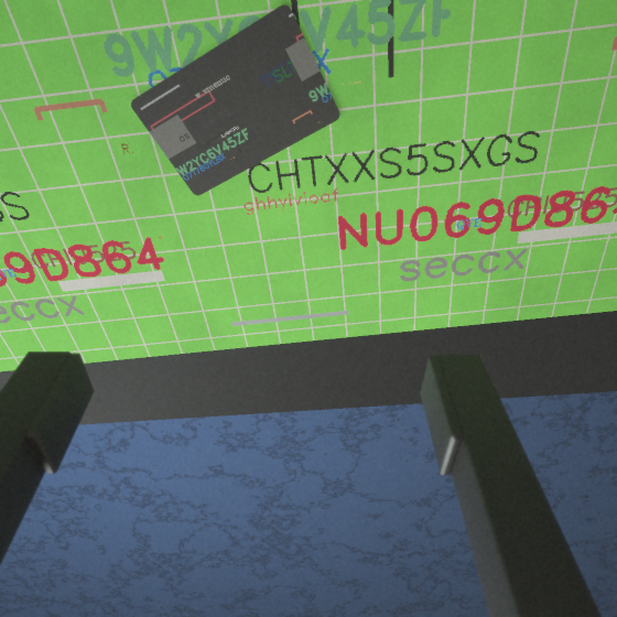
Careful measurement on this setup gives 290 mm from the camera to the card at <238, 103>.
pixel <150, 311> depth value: 381 mm
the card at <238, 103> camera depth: 290 mm
